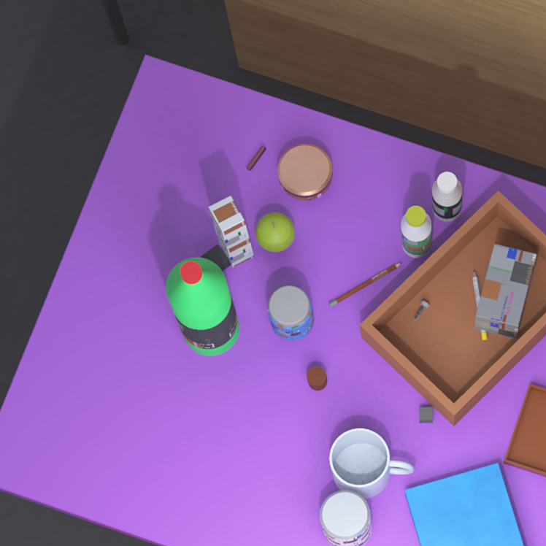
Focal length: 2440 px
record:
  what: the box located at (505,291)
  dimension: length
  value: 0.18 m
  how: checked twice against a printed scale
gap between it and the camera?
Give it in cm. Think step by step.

Real span ≈ 18.0 cm (from the question)
Endpoints: (494, 334), (516, 249)
Apparent span = sqrt((516 - 494)^2 + (334 - 249)^2) = 88 px
Distance from the camera = focal length * real span / apparent span = 2440 * 18.0 / 88 = 499.1 cm
